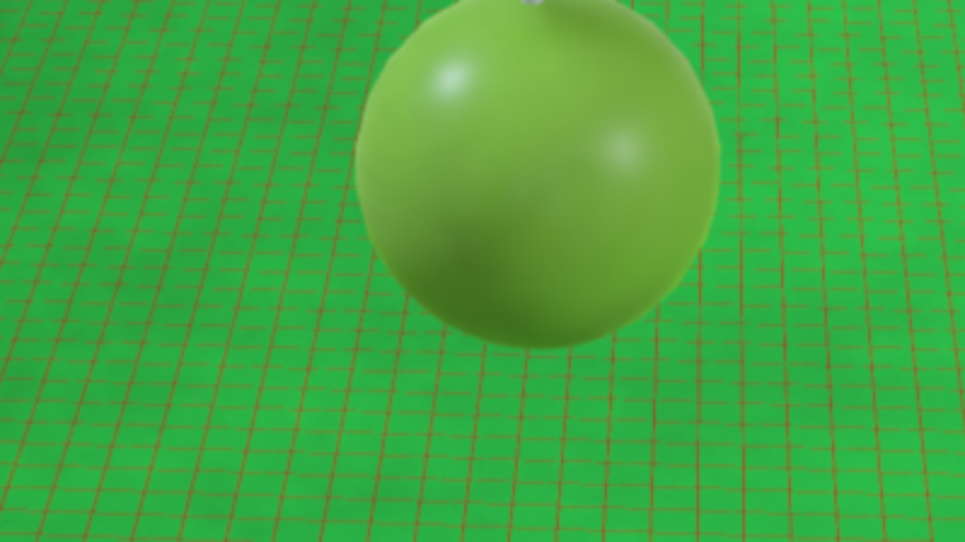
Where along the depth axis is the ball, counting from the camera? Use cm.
approximately 44.5 cm
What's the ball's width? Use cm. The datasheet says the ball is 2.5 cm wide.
2.5 cm
